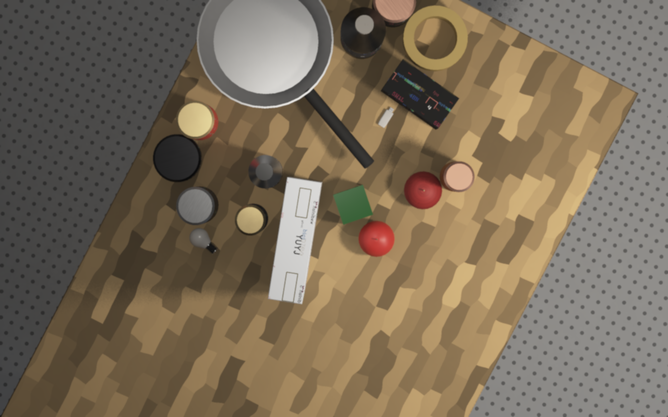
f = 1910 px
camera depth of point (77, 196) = 415 cm
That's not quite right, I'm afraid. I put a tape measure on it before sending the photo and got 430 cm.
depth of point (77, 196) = 430 cm
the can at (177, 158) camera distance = 347 cm
